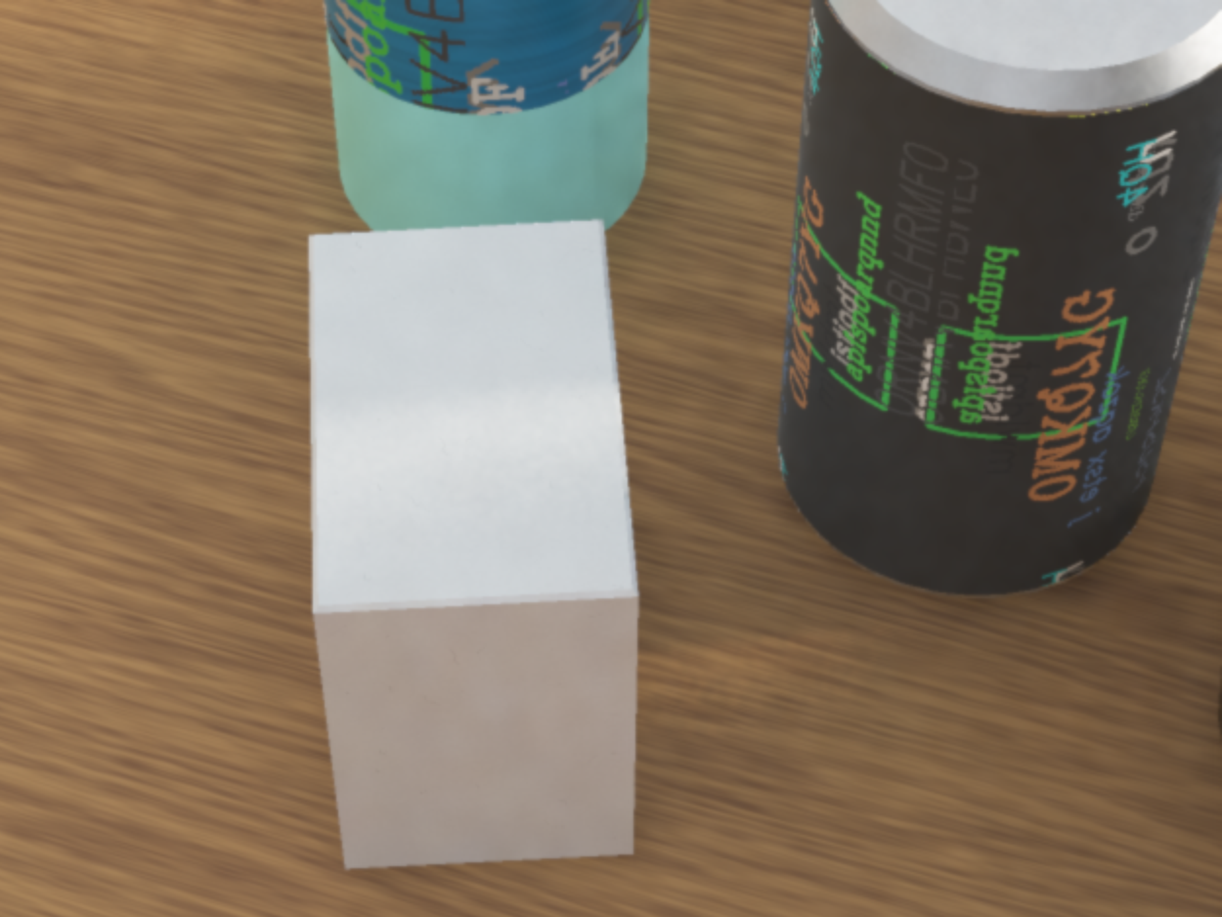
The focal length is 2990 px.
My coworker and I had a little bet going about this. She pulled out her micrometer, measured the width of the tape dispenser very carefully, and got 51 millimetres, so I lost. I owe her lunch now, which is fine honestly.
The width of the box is 46 millimetres.
